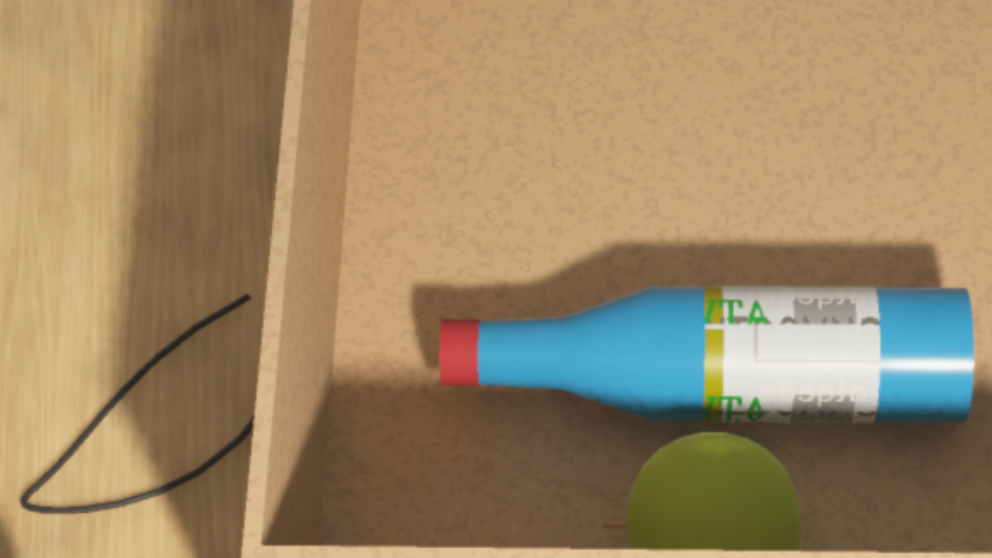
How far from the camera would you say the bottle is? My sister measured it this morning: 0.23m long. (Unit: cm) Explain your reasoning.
Actual size = 23.0 cm (from the question)
Edge pixels: (439, 351), (972, 356)
Size in the image = √((972 - 439)² + (356 - 351)²) = 533 px
Focal length ≈ 2620 px
Depth = focal length × actual size / size in the image = 2620 × 23.0 / 533 = 113.1 cm
